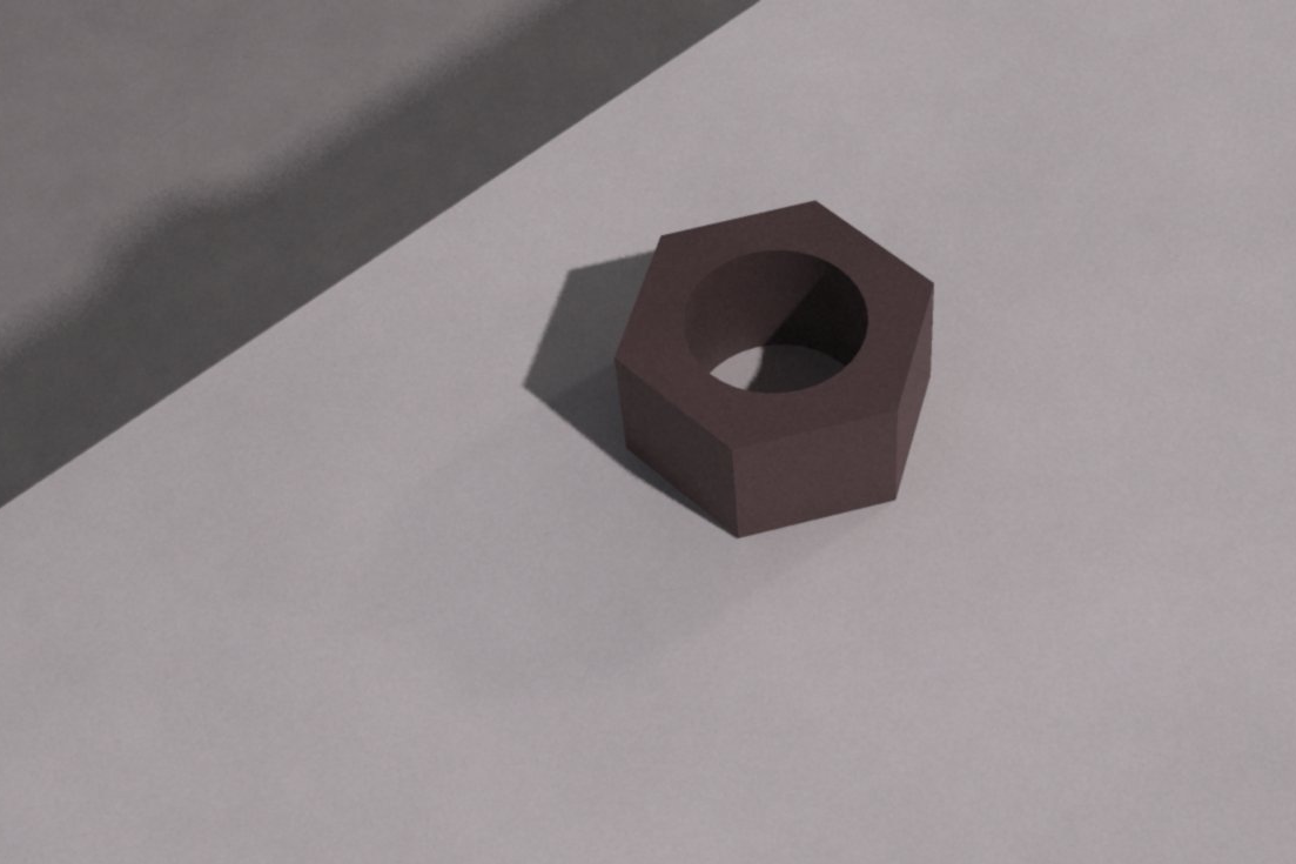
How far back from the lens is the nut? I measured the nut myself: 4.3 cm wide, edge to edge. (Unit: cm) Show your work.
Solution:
Real size: about 4.3 cm (given)
Opposite edges: (620, 405), (930, 334)
Size in pixels = sqrt((930 - 620)^2 + (405 - 334)^2) = 318 px
Focal length: about 2370 px
Depth = focal length * real size / size in pixels = 2370 * 4.3 / 318 = 32.0 cm
